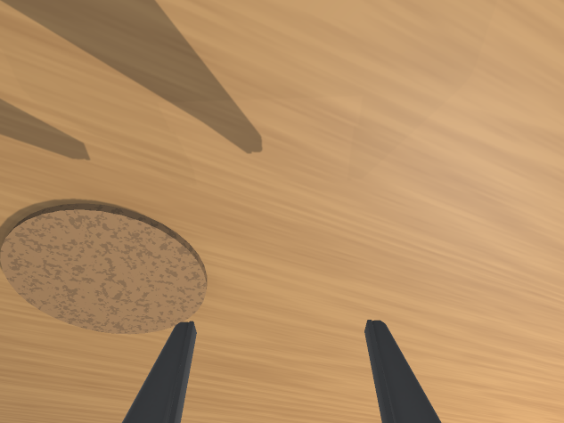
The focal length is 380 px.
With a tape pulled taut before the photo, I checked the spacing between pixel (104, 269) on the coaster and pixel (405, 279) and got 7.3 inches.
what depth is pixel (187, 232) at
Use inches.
8.2 inches

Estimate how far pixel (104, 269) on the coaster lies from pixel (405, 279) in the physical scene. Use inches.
7.3 inches

